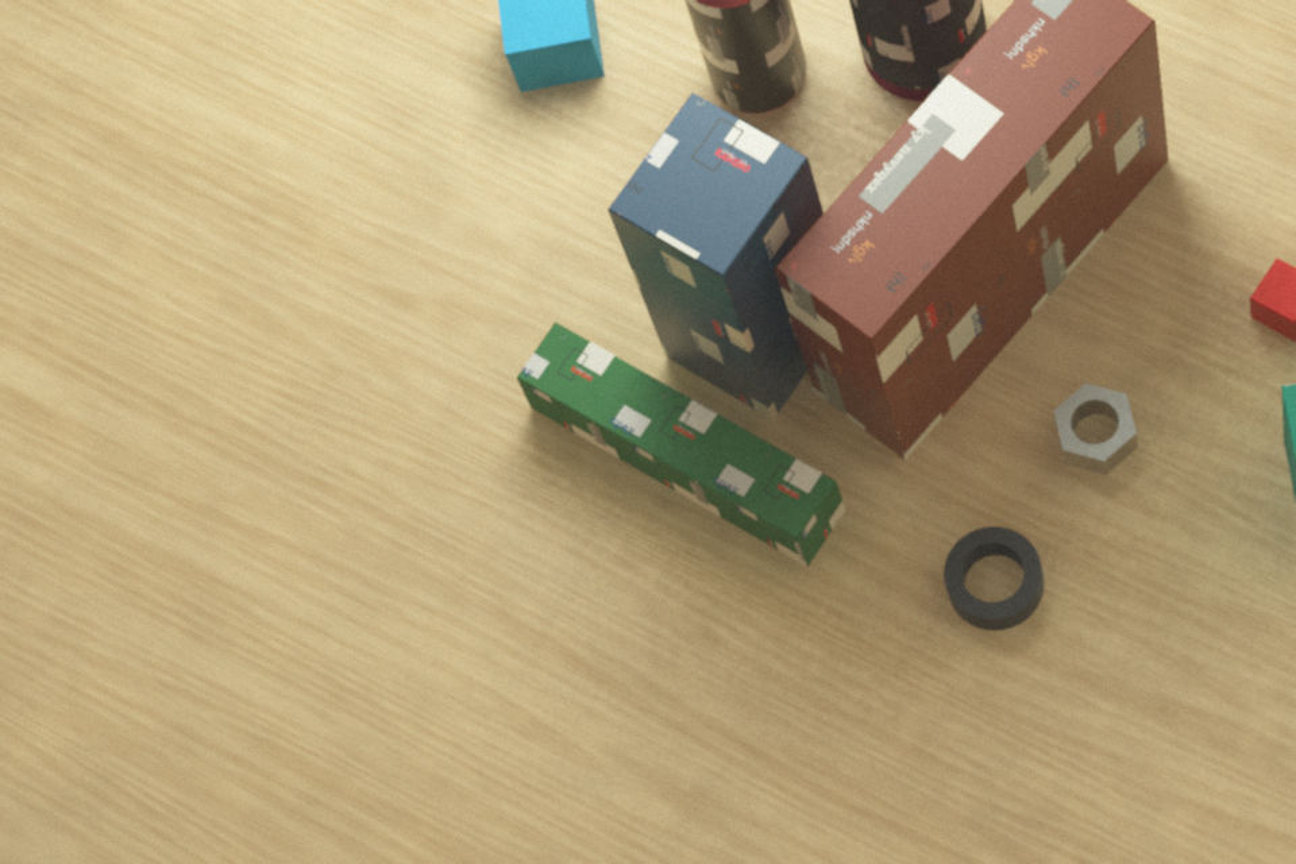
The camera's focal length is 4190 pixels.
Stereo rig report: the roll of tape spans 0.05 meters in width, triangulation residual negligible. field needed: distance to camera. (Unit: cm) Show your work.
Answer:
True size ≈ 5.0 cm, as given
Endpoints: (946, 590), (1041, 566)
Apparent size = √((1041 − 946)² + (590 − 566)²) = 98 px
Depth = focal length × true size / apparent size = 4190 × 5.0 / 98 = 213.8 cm
